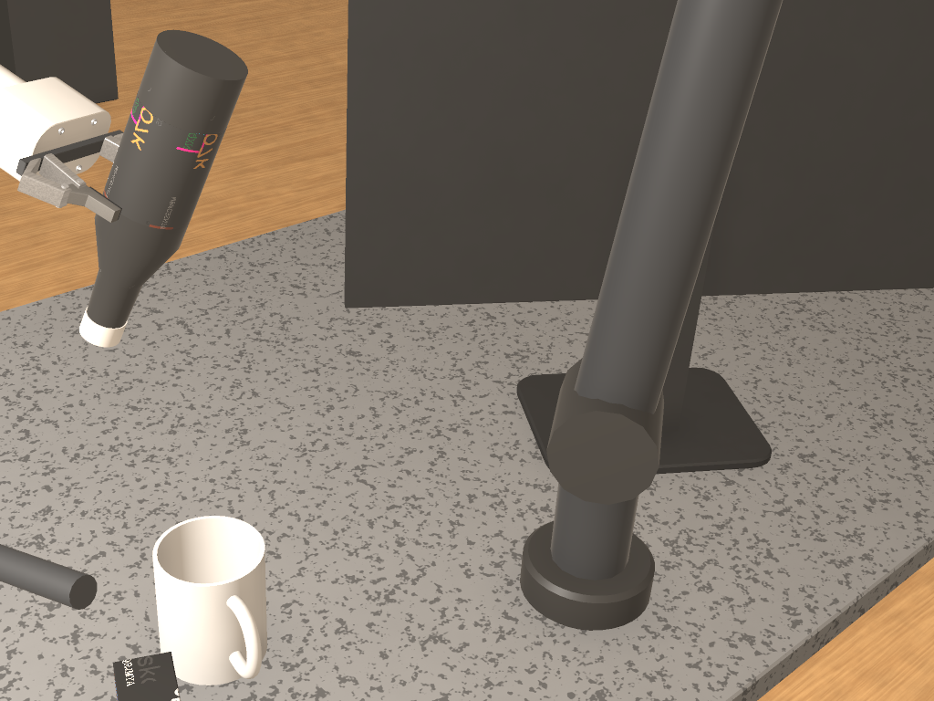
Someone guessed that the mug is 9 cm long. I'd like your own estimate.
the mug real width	7 cm
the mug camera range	85 cm
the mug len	12 cm
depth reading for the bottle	80 cm
